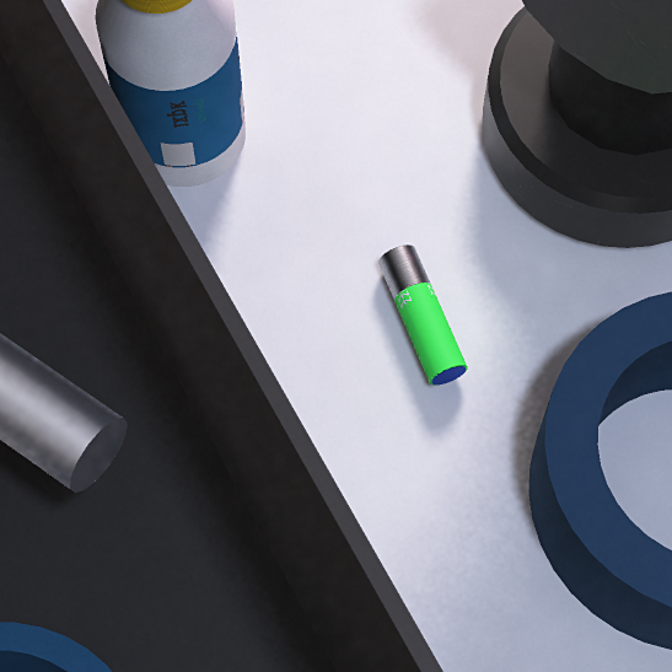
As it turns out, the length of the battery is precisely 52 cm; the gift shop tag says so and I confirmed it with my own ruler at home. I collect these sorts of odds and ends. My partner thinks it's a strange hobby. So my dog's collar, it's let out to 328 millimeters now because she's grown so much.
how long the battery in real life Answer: About 52 millimeters, going by the photo. Is 52 cm a typo?
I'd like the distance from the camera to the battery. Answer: About 573 millimeters.
